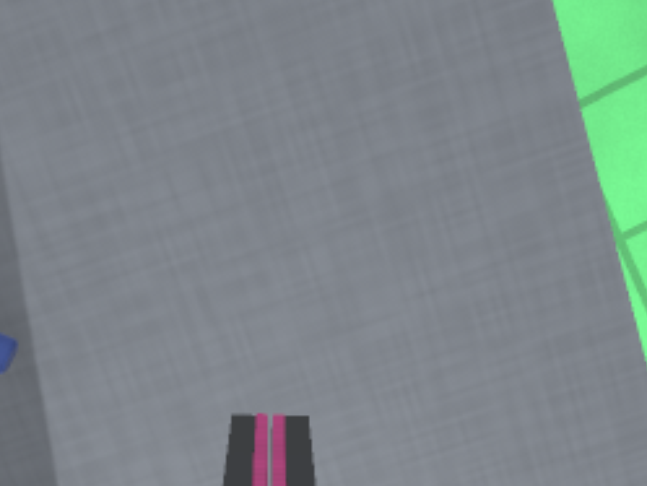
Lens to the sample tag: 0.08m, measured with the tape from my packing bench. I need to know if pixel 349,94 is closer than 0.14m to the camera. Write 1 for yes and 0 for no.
0

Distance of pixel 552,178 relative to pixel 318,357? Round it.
Around 0.08m.

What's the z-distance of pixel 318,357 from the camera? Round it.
Its depth is about 0.19m.

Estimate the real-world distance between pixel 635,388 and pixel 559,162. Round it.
About 0.07m, straight-line.

